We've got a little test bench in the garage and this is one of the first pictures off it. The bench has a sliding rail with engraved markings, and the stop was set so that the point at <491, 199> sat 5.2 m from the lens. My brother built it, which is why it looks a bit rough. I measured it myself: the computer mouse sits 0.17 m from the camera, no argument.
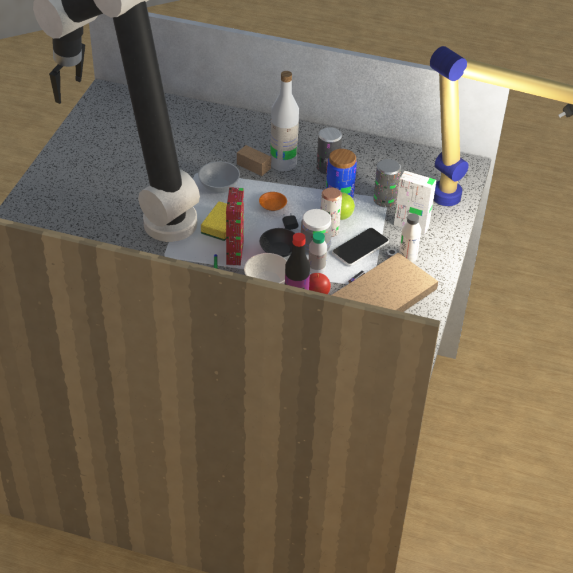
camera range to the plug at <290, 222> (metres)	3.49
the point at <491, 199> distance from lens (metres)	5.2
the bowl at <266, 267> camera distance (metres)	3.36
